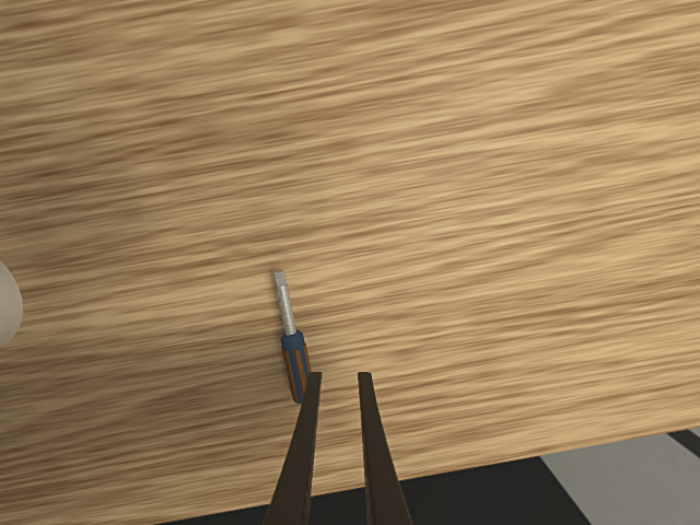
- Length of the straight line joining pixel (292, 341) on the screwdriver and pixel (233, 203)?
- Approximately 10.2 cm
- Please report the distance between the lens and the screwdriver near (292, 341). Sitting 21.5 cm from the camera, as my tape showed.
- 21.5 cm
